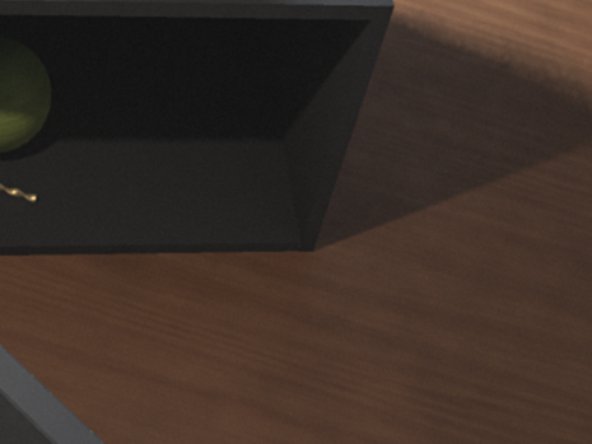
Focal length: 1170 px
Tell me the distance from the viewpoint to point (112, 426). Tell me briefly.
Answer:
Approximately 67.2 cm.
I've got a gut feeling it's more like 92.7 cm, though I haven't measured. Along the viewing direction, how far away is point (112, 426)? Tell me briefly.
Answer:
Looks like 67.2 cm.
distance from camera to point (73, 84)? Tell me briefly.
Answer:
Estimated at 81.5 cm.
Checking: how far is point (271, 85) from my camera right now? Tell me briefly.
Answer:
Approximately 84.6 cm.
